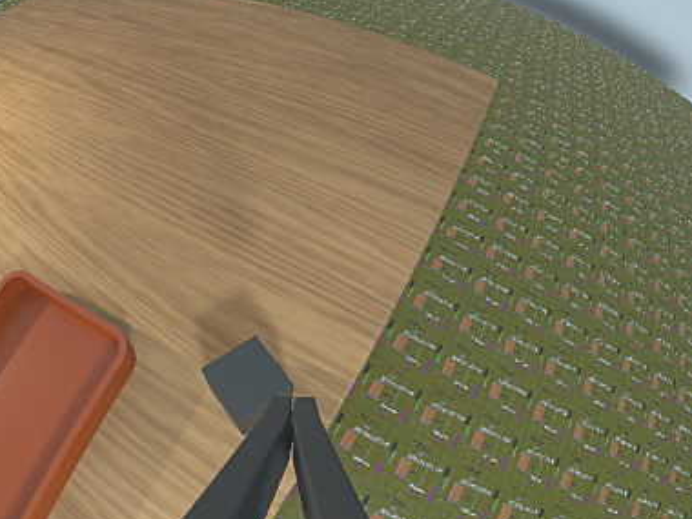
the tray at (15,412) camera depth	25 cm.
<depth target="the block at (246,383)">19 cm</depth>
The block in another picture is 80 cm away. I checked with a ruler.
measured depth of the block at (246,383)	19 cm.
